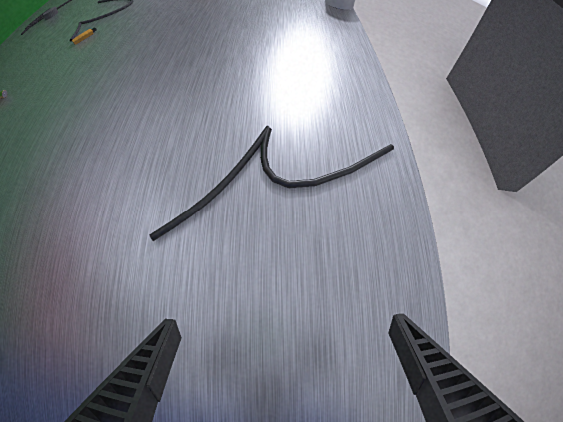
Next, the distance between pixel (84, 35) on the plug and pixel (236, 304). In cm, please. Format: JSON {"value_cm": 52.4}
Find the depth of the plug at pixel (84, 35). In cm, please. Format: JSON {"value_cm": 32.9}
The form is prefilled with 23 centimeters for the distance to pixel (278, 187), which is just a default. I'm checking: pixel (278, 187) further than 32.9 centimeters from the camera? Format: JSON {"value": false}
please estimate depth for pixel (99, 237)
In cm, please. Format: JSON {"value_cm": 19.1}
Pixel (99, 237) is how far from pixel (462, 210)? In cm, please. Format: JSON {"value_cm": 126}
